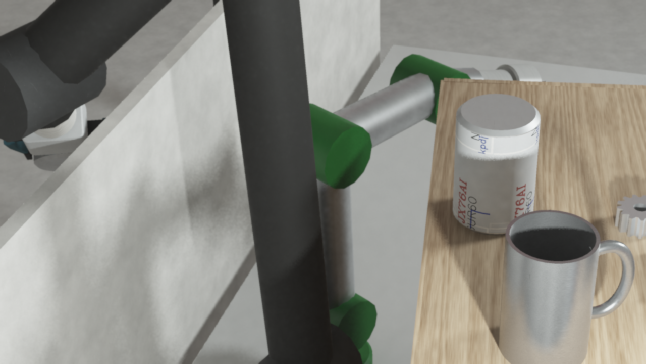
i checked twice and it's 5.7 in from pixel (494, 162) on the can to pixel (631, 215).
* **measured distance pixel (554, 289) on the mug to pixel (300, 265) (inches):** 19
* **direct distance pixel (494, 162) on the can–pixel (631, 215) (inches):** 5.7
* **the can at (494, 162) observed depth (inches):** 42.4
